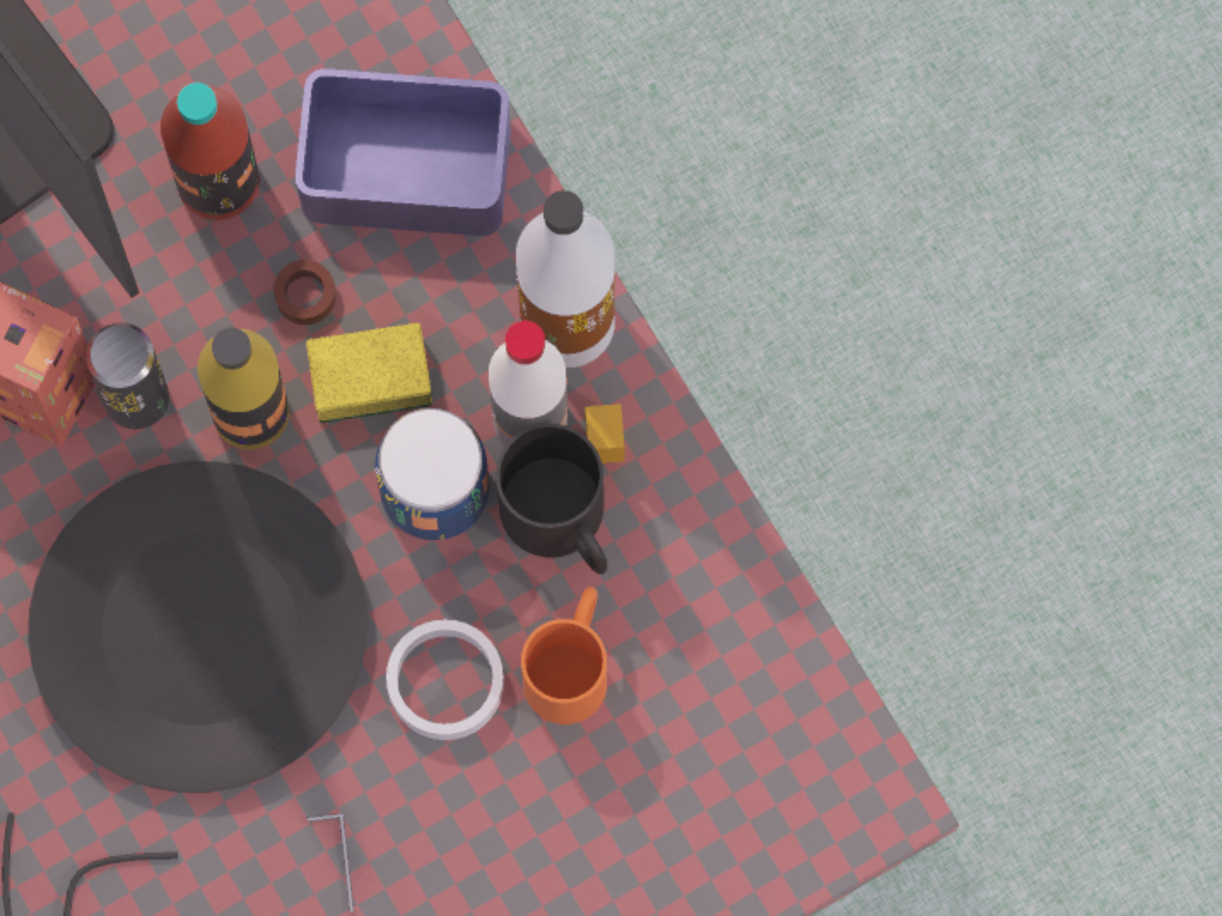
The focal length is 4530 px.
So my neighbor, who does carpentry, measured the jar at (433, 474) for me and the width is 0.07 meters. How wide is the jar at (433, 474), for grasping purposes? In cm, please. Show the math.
Real span ≈ 7.0 cm (as stated)
So the width is 7.0 cm.
